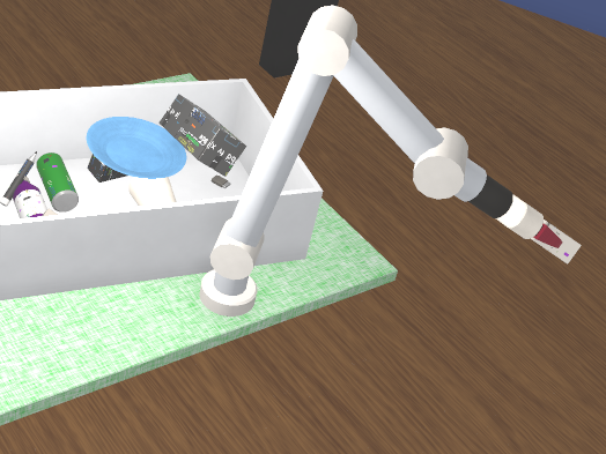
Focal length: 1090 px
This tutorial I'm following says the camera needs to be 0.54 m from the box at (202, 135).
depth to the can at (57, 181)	2.11 m
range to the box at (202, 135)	2.05 m
